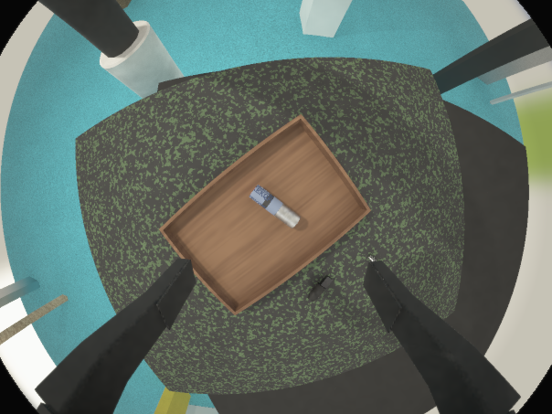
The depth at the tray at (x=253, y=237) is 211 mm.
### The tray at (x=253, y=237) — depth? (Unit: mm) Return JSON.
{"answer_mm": 211}

